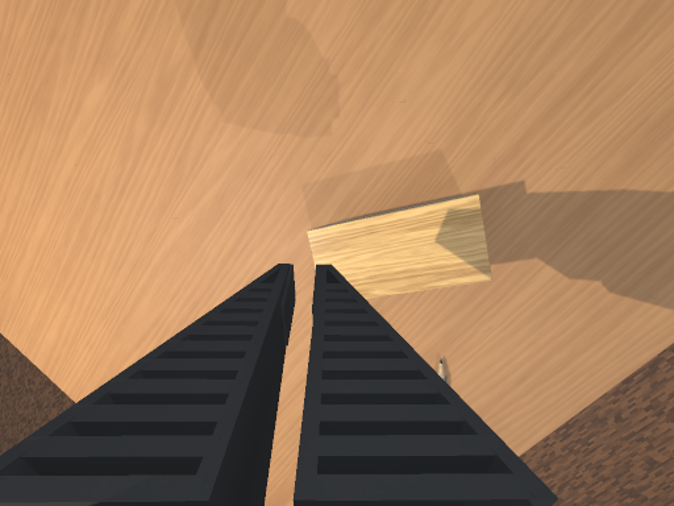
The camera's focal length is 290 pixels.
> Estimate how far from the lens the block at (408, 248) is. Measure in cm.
18.3 cm
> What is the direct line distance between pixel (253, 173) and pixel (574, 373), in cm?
29.4 cm
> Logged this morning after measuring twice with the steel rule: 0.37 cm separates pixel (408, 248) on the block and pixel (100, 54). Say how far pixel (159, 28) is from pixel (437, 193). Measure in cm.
26.3 cm
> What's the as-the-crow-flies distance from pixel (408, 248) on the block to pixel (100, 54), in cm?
It looks closer to 31.4 cm, so I'd double-check that 0.37 cm.
